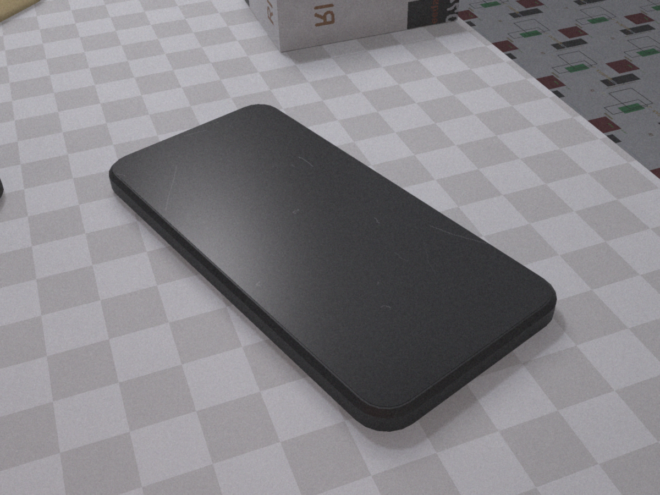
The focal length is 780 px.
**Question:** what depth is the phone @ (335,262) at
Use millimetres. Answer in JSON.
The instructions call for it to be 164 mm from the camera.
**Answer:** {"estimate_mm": 221}

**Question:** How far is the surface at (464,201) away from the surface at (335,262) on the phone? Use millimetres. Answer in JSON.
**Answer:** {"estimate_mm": 58}

